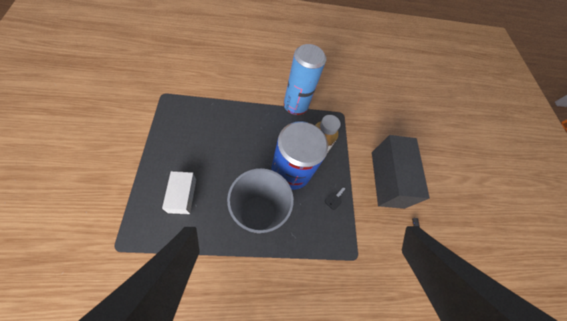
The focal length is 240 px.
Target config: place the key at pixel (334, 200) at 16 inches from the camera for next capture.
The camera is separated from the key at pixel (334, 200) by 16.9 inches.
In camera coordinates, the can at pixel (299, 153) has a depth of 13.3 inches.
